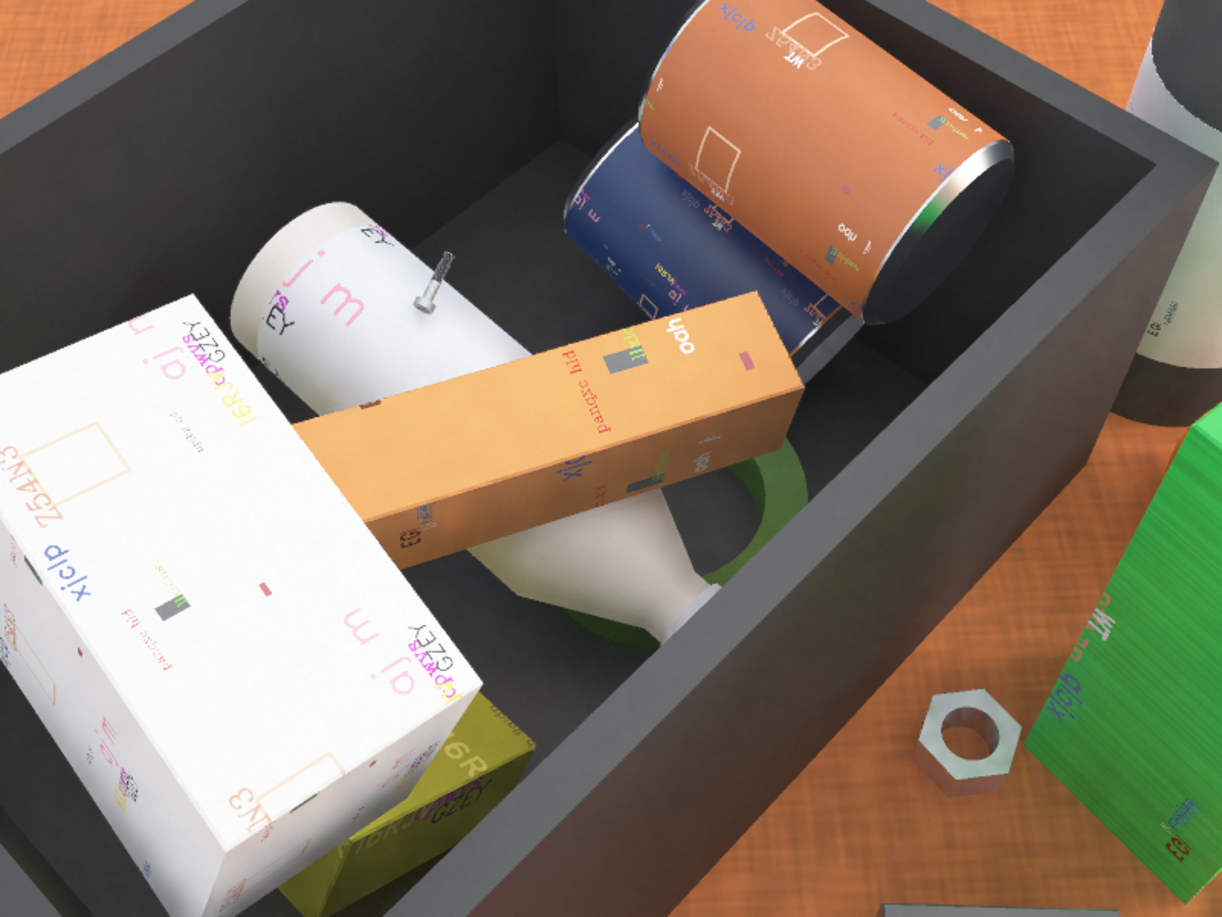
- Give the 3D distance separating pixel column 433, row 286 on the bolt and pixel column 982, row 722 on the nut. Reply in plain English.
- The direct distance between pixel column 433, row 286 on the bolt and pixel column 982, row 722 on the nut works out to 0.249 metres.
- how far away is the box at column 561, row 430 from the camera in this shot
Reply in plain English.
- The depth of the box at column 561, row 430 is 0.454 metres.
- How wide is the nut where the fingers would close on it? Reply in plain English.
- The nut measures 0.032 metres across.
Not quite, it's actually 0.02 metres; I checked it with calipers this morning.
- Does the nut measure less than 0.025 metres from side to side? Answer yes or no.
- yes
